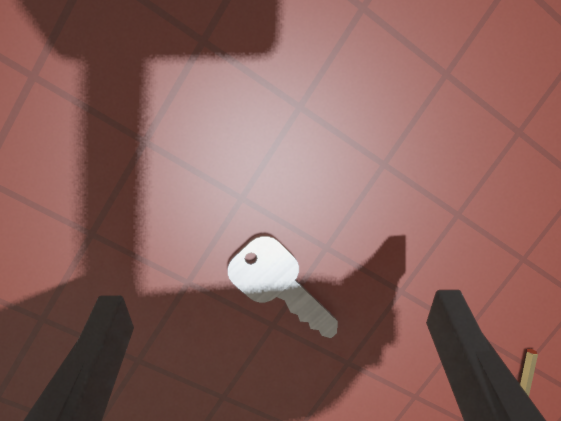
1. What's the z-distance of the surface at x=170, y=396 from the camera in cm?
Approximately 12.8 cm.
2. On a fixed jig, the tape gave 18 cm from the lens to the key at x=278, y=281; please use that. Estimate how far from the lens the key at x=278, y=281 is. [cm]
No need to estimate: it's 18 cm.
